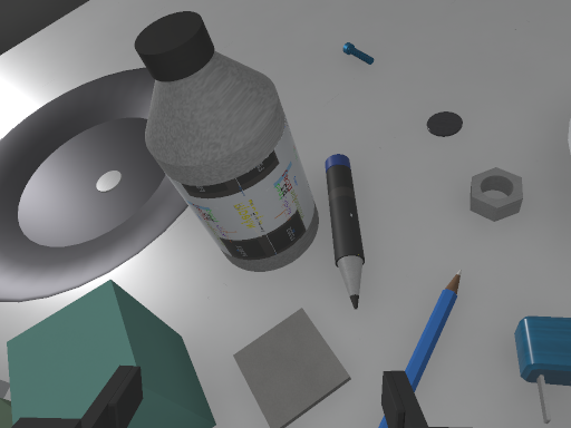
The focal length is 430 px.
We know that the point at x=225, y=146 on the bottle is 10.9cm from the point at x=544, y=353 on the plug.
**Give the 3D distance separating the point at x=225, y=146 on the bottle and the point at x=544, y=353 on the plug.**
10.9cm

